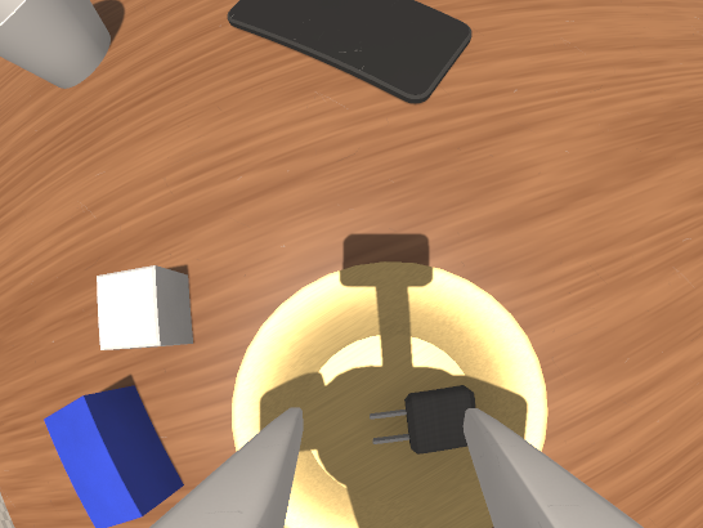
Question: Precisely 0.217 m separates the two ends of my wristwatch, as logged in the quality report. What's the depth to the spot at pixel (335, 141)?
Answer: about 0.219 m

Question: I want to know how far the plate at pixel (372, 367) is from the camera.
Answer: about 0.193 m

